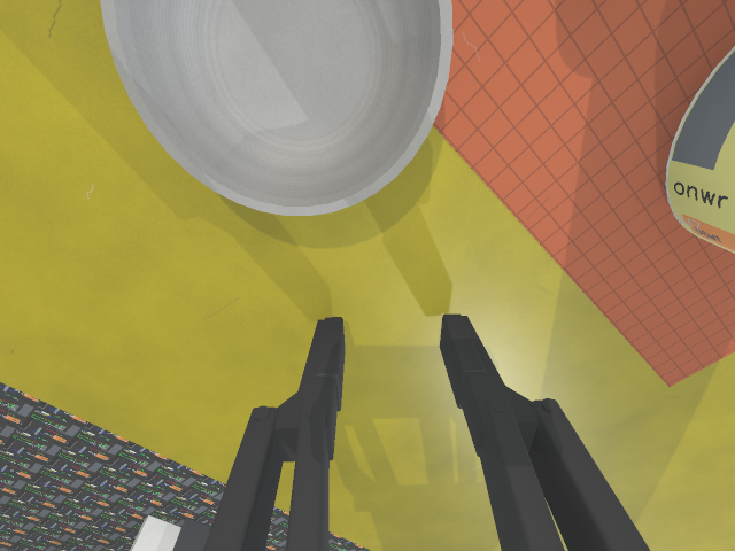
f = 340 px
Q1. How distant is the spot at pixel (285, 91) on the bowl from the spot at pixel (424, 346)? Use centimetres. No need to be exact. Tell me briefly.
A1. Around 12cm, point to point.

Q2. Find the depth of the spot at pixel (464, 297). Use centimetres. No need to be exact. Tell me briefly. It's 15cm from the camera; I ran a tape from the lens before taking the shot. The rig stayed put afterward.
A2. 15cm, as you mentioned.

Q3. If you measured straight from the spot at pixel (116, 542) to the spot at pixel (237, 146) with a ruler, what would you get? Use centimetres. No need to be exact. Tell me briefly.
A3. Straight line: 283cm.

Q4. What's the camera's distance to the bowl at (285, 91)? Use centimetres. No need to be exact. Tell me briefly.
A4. 10cm from the camera.

